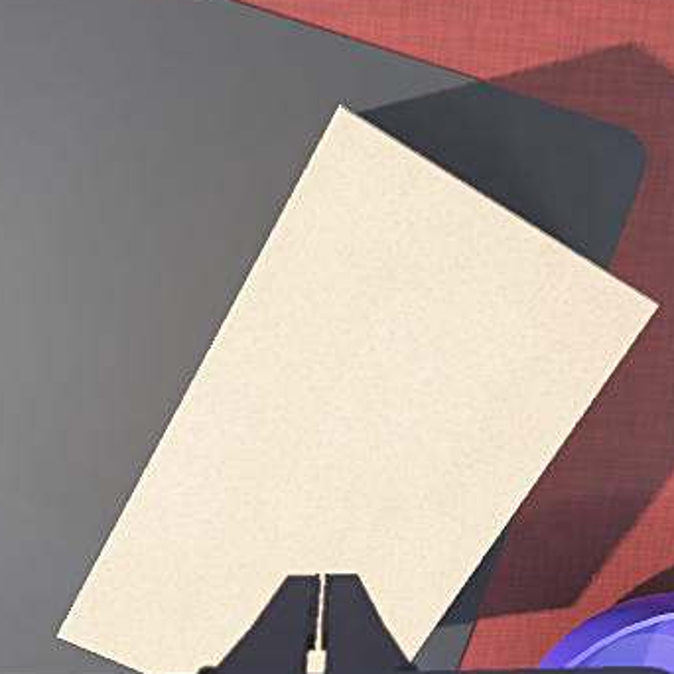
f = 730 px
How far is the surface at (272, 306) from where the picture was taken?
244 mm
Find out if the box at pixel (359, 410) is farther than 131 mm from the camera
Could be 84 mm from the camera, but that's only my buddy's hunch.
Yes
